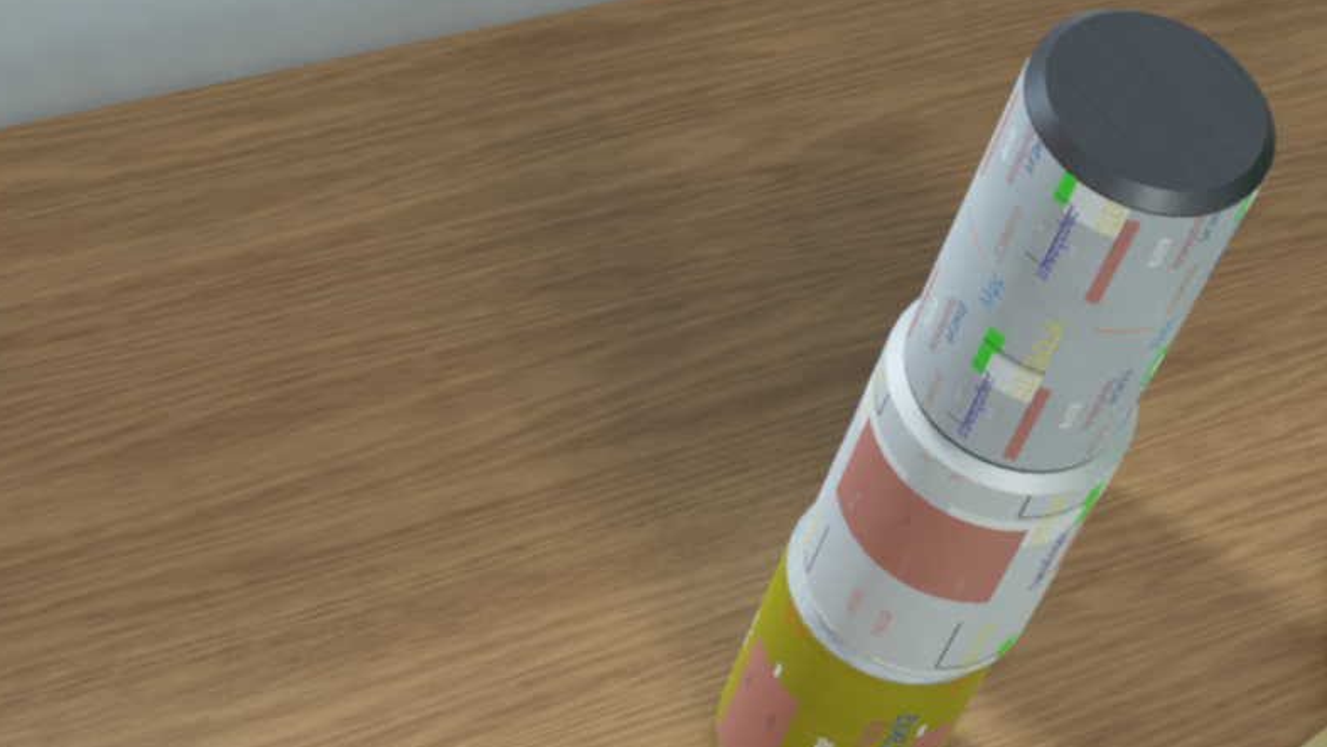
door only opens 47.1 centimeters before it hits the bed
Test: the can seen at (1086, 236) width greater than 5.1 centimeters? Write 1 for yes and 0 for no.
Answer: 1
